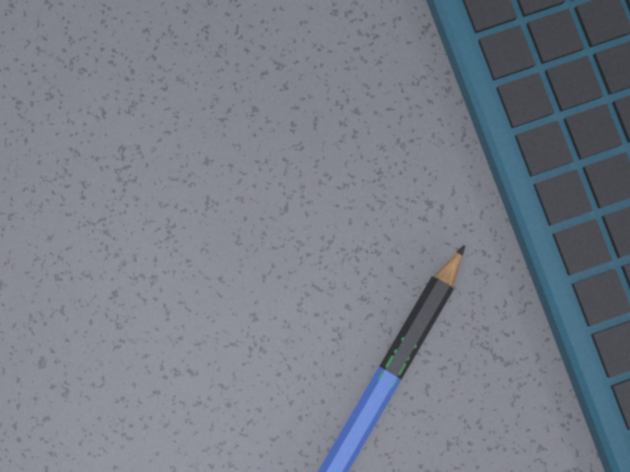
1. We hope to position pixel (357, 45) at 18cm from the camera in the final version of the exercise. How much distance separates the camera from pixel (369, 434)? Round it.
Approximately 30cm
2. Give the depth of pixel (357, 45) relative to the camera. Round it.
Approximately 32cm
